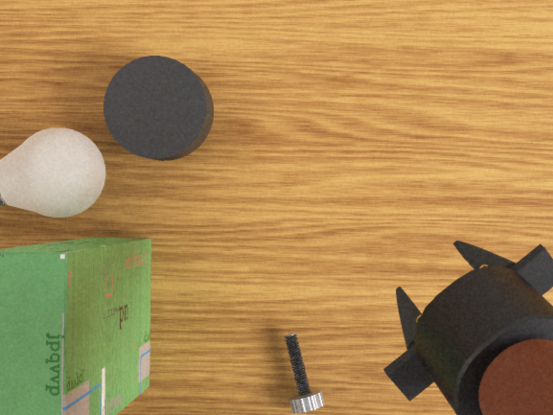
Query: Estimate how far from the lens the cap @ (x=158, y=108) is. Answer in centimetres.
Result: 57.8 centimeters
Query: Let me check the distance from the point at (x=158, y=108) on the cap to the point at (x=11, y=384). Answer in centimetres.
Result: 19.5 centimeters
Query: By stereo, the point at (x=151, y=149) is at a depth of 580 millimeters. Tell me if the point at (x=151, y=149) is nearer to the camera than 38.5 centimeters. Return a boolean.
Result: false
